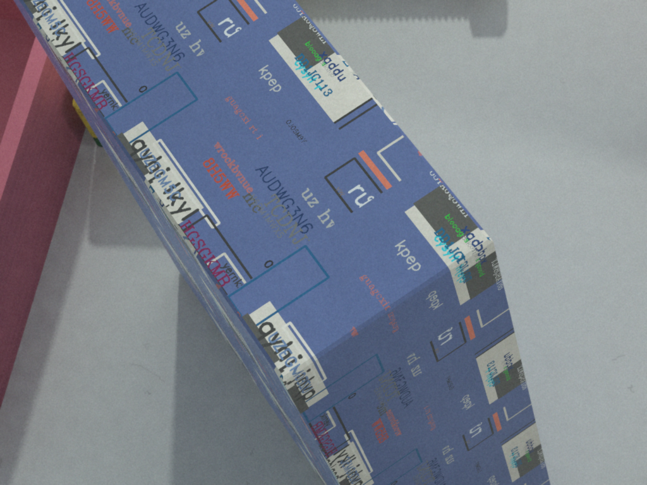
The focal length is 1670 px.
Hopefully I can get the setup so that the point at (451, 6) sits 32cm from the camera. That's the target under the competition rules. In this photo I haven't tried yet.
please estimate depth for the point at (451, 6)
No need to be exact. 66cm
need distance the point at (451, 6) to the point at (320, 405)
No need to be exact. 31cm
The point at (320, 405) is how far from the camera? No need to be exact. 39cm
